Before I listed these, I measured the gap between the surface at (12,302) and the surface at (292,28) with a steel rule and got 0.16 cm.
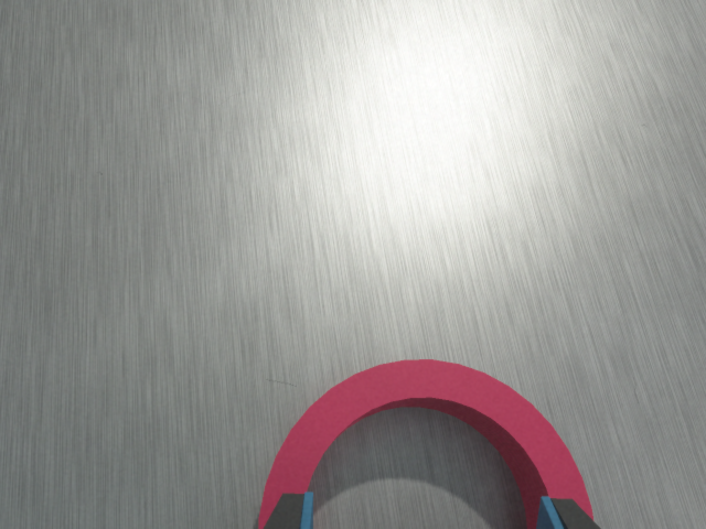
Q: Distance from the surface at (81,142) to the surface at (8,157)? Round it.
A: 0.03m.
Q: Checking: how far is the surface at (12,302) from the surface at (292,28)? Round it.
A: That 0.16 cm doesn't fit this picture. I'd estimate 0.16m.
